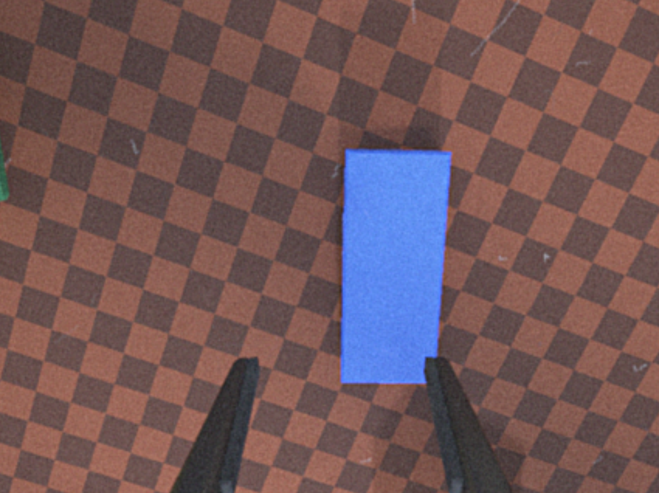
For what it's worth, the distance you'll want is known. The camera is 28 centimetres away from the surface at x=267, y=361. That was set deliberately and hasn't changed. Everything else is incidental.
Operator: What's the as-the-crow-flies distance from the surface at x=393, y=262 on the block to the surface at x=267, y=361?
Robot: About 10.4 centimetres
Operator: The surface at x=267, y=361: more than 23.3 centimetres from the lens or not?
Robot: Yes
